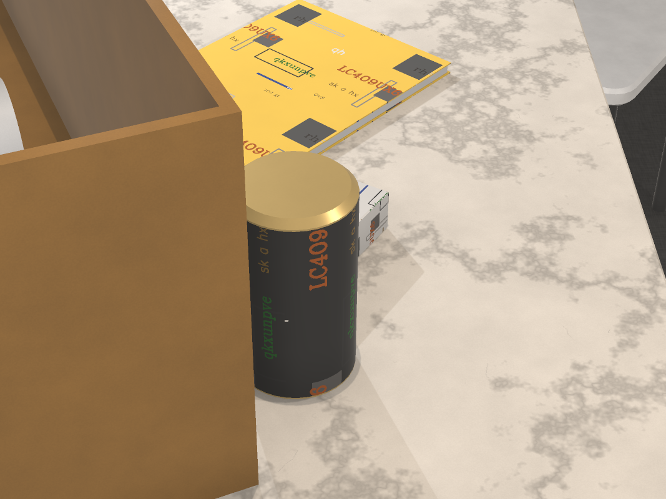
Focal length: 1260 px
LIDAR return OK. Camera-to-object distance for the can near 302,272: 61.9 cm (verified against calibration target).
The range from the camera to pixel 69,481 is 57.5 cm.
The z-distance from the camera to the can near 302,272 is 61.9 cm.
